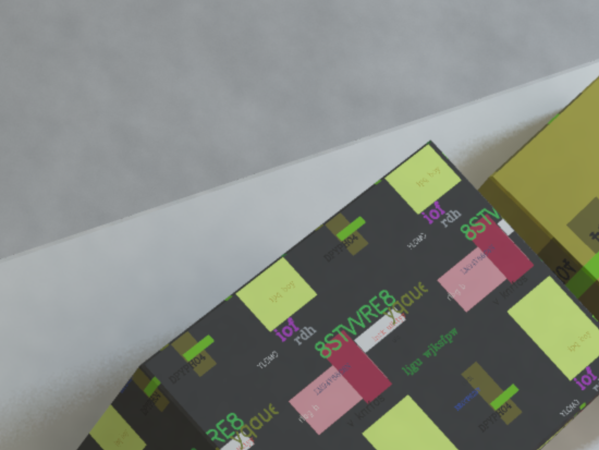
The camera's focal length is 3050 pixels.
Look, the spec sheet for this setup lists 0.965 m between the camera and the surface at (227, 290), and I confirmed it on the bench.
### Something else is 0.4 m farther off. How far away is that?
Going by the figure you gave, it's 1.365 m.

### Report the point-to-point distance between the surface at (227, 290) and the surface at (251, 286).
It comes to 0.103 m.

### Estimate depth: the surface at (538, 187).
The depth is 0.993 m.

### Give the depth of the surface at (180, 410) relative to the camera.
It's 0.837 m away.

